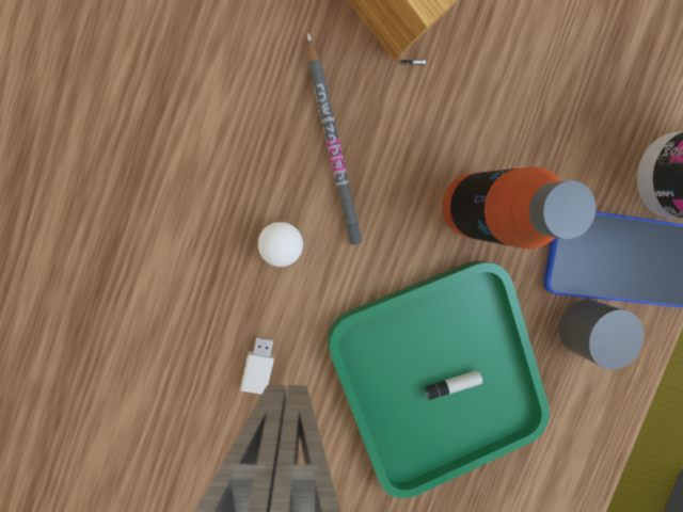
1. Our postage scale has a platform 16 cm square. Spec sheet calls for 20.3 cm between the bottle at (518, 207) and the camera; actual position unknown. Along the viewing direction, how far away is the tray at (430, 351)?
34.9 cm
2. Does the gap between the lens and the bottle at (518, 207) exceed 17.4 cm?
yes
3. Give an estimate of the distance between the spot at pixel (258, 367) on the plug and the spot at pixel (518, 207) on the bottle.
20.2 cm
